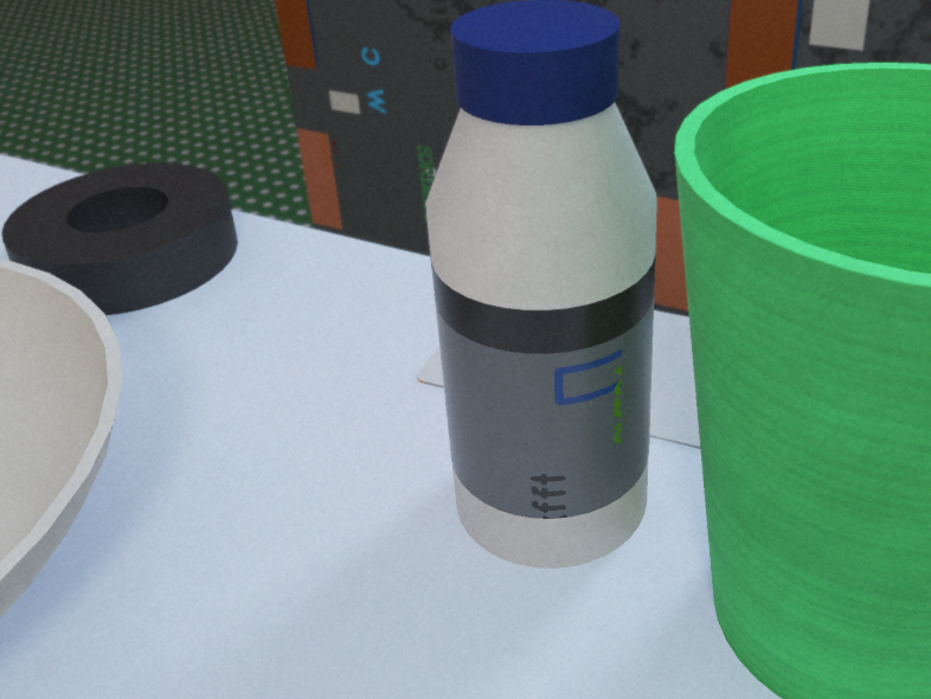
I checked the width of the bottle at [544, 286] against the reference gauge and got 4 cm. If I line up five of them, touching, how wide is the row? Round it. 20 cm.
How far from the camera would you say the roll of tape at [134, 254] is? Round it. About 28 cm.
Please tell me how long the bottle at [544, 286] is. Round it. About 11 cm.
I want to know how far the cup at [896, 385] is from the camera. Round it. About 12 cm.
